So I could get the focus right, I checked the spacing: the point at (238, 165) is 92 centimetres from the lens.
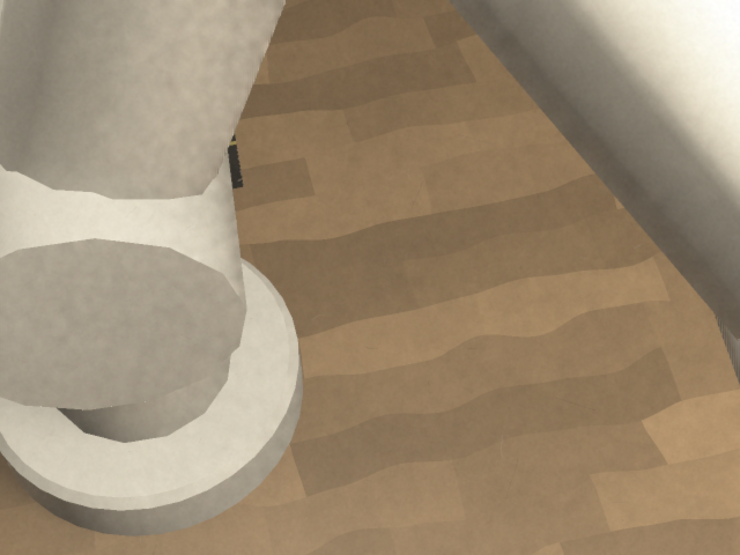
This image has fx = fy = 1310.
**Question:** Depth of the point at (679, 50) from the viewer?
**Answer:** 35.5 centimetres

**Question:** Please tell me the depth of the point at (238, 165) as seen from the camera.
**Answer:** 92 centimetres

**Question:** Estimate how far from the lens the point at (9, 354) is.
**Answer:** 63.4 centimetres

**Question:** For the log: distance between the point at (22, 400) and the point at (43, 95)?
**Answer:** 18.8 centimetres

